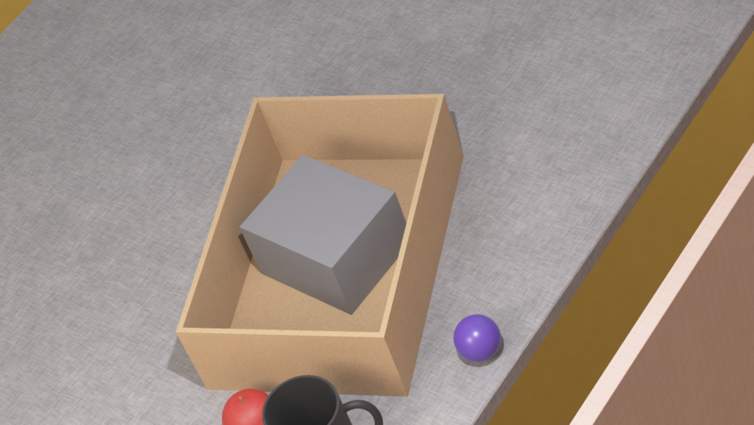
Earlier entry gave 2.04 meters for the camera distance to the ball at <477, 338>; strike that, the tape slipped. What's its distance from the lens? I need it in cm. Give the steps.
Real span ≈ 5.6 cm
Edge pixels: (453, 338), (501, 338)
Apparent span = 501 − 453 = 48 px
Focal length ≈ 1830 px
Distance from the camera = focal length × real span ÷ apparent span = 1830 × 5.6 ÷ 48 = 213.5 cm
